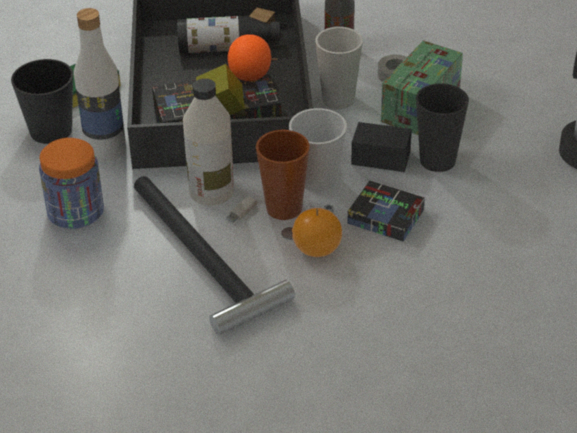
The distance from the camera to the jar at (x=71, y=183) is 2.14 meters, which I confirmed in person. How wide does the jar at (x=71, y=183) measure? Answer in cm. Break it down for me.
Distance from the camera ≈ 214.0 cm, as given
Edges: (42, 187), (99, 179)
Apparent size = √((99 − 42)² + (187 − 179)²) = 58 px
Focal length ≈ 1320 px
Real size = distance from the camera × apparent size / focal length = 214.0 × 58 / 1320 = 9.4 cm
